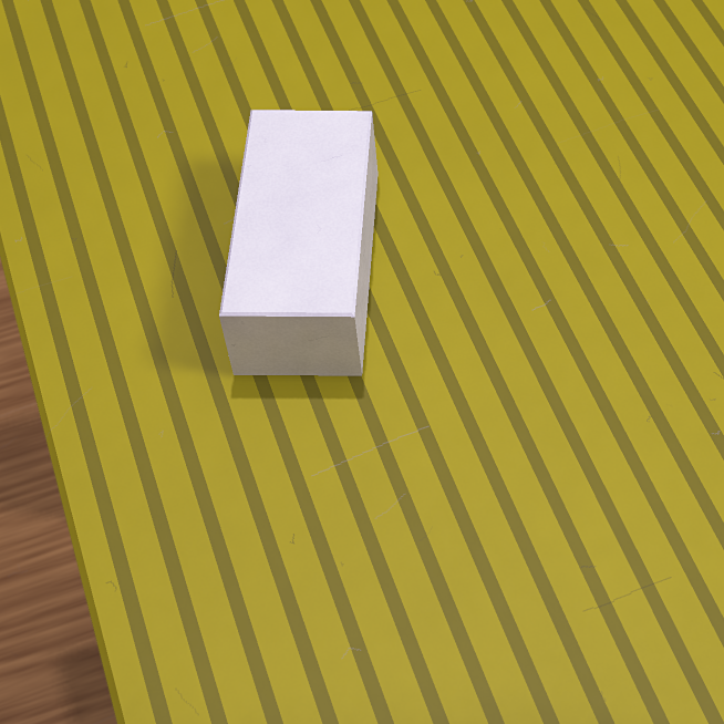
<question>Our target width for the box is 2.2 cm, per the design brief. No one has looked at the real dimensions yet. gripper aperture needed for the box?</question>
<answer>3.9 cm</answer>
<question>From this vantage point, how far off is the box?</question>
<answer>42.2 cm</answer>
